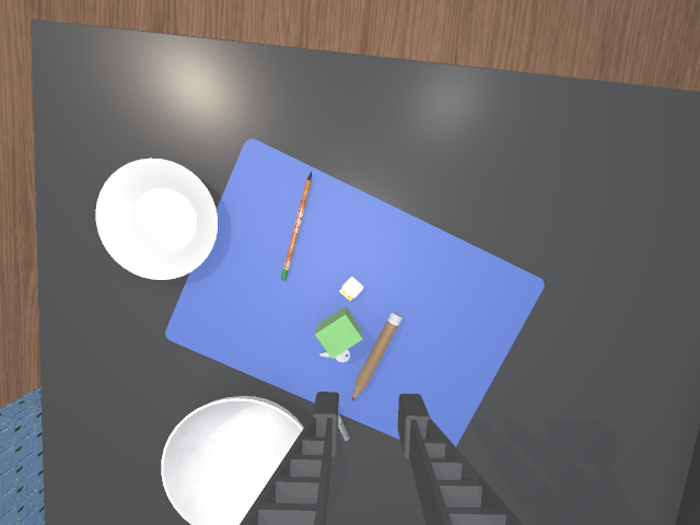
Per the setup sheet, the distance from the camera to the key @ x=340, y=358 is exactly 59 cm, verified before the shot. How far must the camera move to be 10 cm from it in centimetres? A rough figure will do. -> 49 cm
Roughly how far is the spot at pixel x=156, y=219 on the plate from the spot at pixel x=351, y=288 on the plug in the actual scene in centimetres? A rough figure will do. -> about 36 cm
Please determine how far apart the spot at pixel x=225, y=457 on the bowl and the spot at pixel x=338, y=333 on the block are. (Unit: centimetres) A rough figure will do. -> about 35 cm
